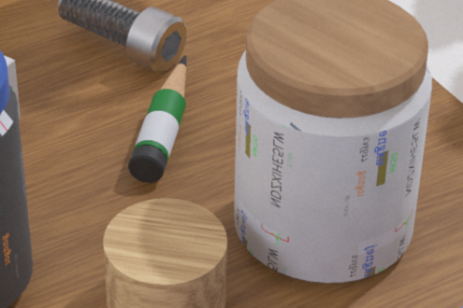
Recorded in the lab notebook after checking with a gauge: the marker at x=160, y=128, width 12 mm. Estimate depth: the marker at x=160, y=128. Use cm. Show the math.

Actual size ≈ 1.2 cm, as given
Opposite edges: (147, 113), (179, 123)
Size in pixels = √((179 - 147)² + (123 - 113)²) = 34 px
Focal length ≈ 1420 px
Distance from the camera = focal length · actual size / size in pixels = 1420 · 1.2 / 34 = 50.1 cm
